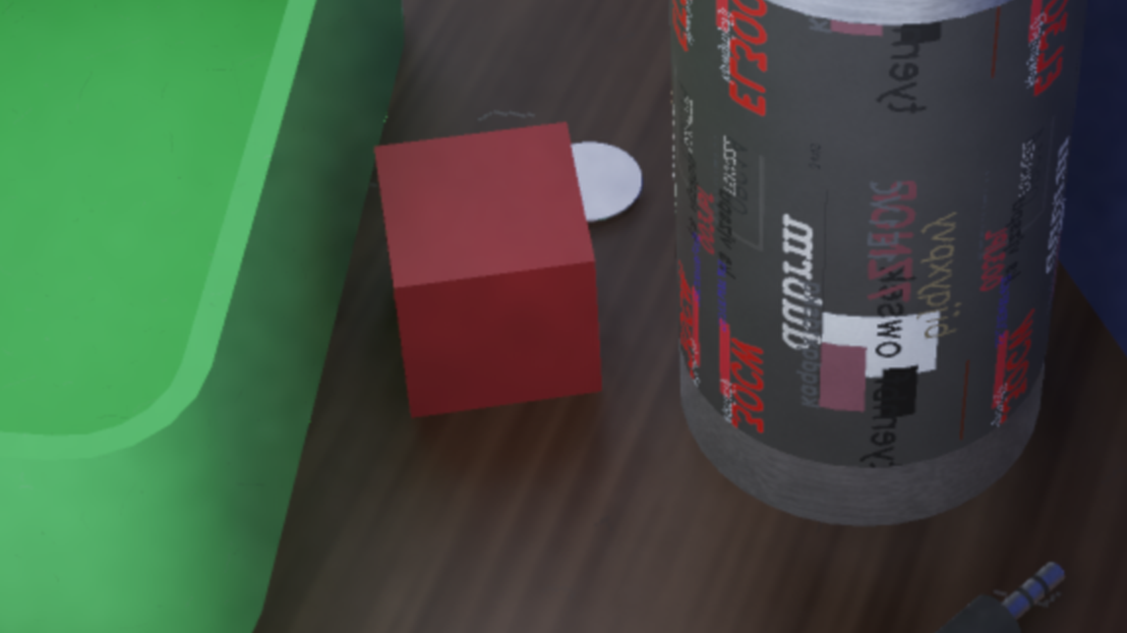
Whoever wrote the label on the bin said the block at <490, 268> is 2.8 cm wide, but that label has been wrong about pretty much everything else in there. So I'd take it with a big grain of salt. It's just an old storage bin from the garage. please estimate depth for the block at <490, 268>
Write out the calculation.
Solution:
Actual size: about 3.2 cm
Endpoints: (392, 282), (593, 254)
Size in pixels = sqrt((593 - 392)^2 + (282 - 254)^2) = 203 px
Focal length: about 2910 px
Distance from the camera = focal length * actual size / size in pixels = 2910 * 3.2 / 203 = 45.9 cm
